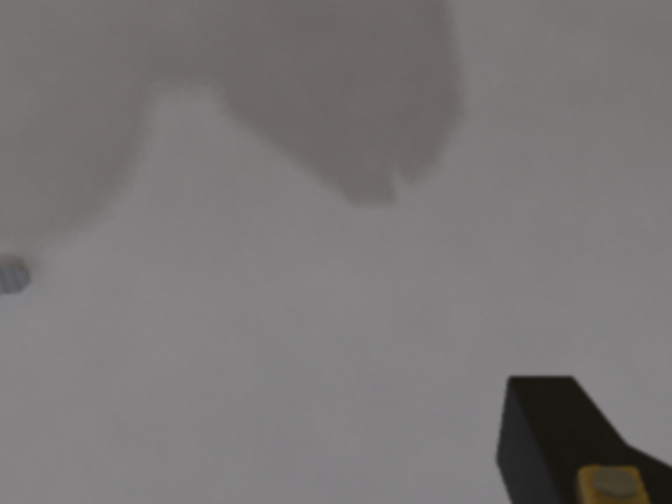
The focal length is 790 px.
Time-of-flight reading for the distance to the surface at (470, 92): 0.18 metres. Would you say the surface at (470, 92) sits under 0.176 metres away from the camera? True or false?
False.

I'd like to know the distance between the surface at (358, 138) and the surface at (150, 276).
0.054 metres.

